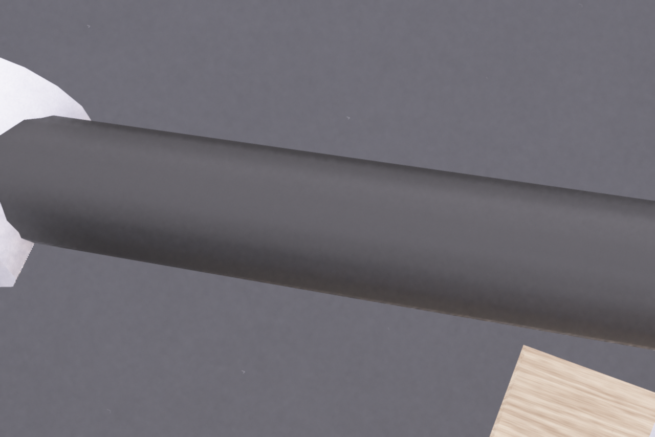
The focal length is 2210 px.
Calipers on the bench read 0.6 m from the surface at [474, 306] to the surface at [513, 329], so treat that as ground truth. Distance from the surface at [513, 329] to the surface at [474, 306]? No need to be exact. The answer is 0.6 m.
